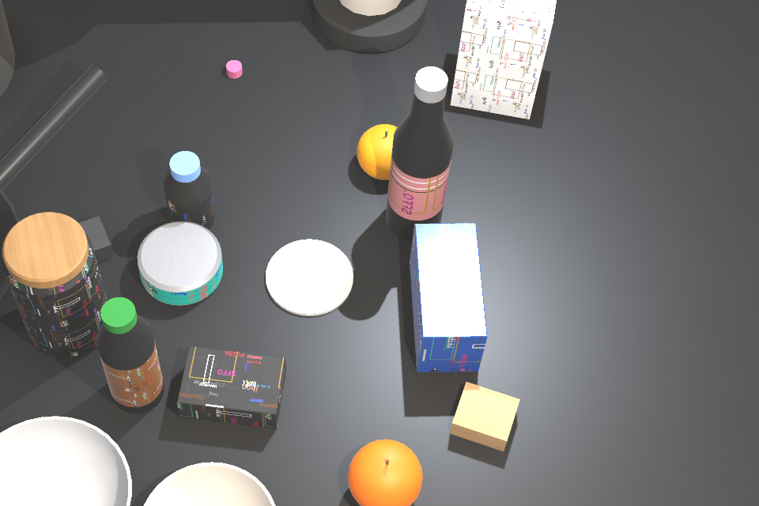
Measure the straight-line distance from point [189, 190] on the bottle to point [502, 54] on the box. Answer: ~36.8 cm
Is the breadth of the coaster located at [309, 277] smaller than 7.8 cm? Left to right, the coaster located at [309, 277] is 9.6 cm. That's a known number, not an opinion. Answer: No
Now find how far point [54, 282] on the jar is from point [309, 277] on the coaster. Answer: ~29.9 cm
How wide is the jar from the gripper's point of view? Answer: ~8.5 cm
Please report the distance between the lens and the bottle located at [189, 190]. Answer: ~135 cm
